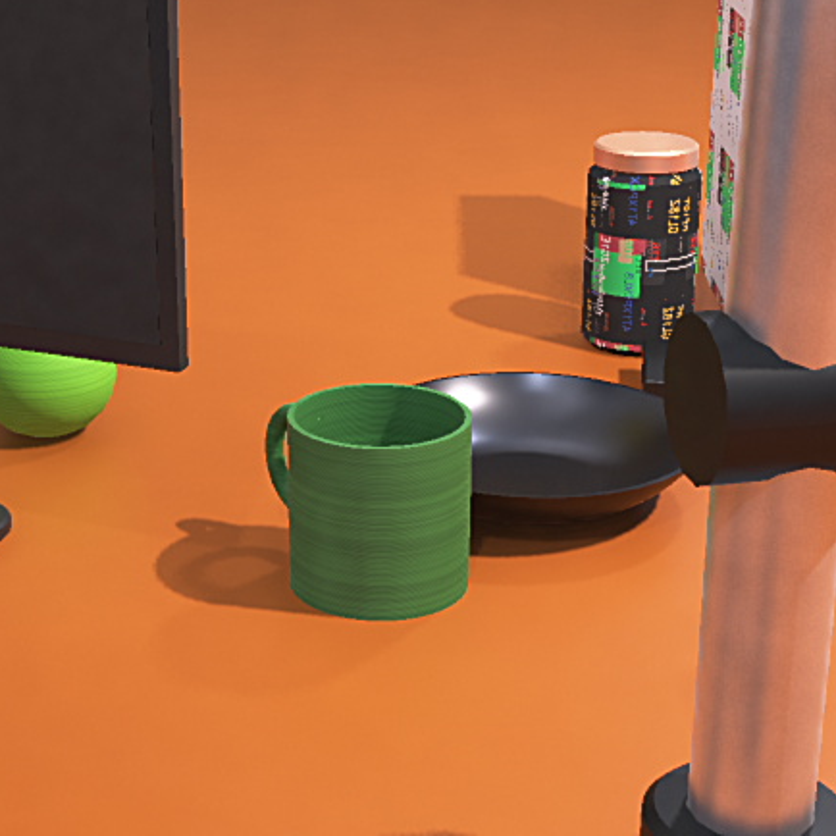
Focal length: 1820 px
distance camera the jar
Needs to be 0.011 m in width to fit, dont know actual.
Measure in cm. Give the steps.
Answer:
Real span: about 6.9 cm
Edge pixels: (586, 240), (696, 246)
Span in the image = sqrt((696 - 586)^2 + (246 - 240)^2) = 110 px
Depth = focal length * real span / span in the image = 1820 * 6.9 / 110 = 114.2 cm
